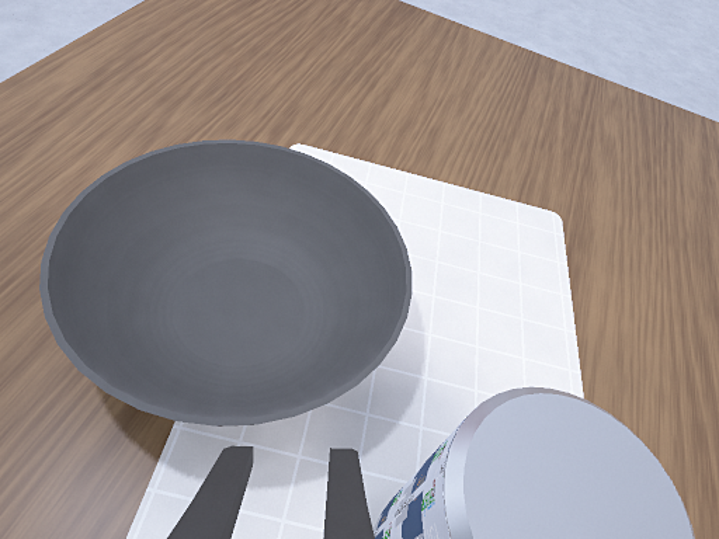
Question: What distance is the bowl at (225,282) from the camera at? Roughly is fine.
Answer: About 11 inches.

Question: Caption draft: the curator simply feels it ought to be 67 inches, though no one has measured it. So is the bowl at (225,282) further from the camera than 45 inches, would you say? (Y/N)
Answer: N

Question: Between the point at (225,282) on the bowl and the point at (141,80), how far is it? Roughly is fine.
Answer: approx 8 inches

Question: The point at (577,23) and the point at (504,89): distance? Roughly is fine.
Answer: Just about 82 inches.

